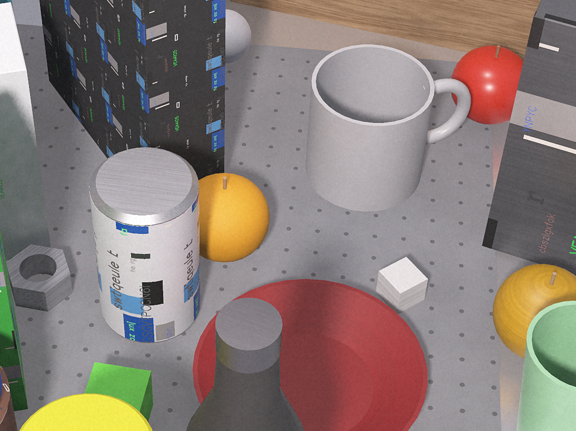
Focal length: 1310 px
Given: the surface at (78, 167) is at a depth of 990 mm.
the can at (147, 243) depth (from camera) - 802 mm.
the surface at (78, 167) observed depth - 990 mm.
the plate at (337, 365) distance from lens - 869 mm.
